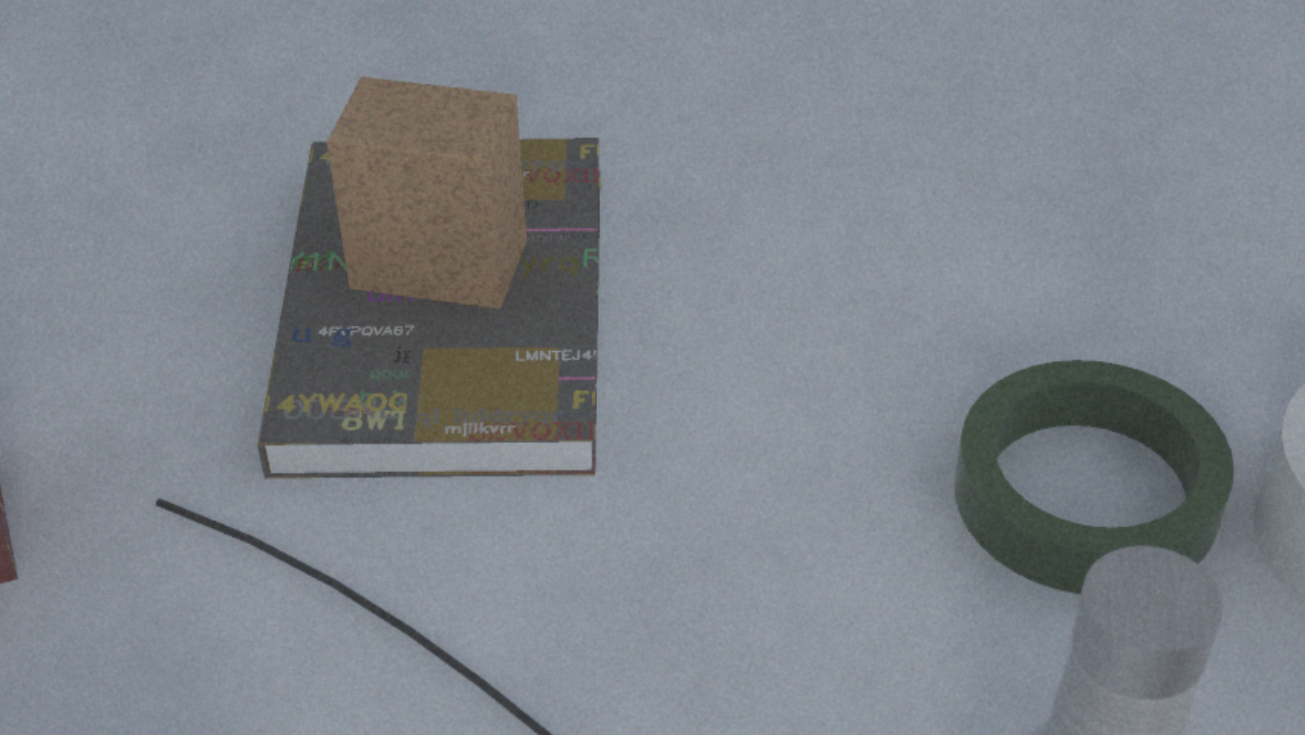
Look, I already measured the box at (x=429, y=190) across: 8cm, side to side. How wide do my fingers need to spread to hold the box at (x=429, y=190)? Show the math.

Actual size = 8.0 cm (your figure)
So the width is 8.0 cm.
